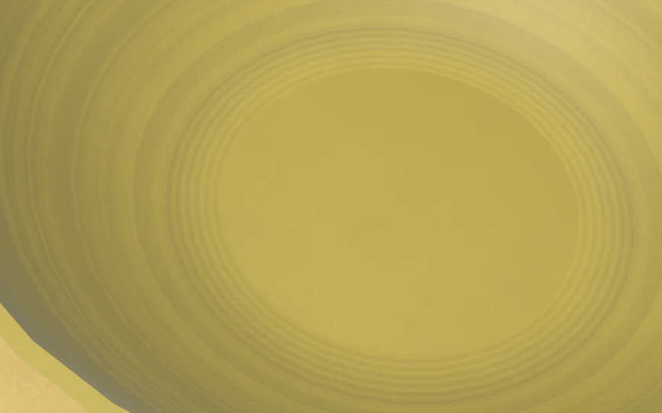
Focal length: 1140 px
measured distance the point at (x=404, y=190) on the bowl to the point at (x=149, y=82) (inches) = 2.4
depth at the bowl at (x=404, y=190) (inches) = 9.9
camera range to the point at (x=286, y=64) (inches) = 10.6
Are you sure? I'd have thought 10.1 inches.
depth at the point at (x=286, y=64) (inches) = 10.6
